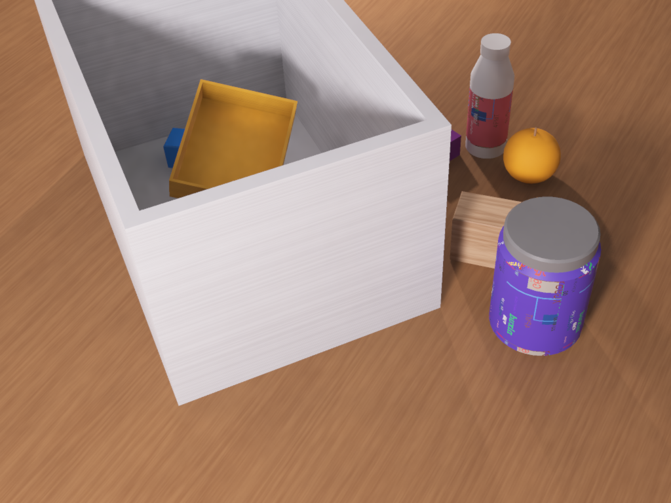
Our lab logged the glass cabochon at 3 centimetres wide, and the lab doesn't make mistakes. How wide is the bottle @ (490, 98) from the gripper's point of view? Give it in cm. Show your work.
Distance ≈ 94.9 cm
Edges: (469, 94), (512, 97)
Size in the image = √((512 − 469)² + (97 − 94)²) = 43 px
Focal length ≈ 900 px
True size = distance × size in the image ÷ focal length = 94.9 × 43 ÷ 900 = 4.5 cm
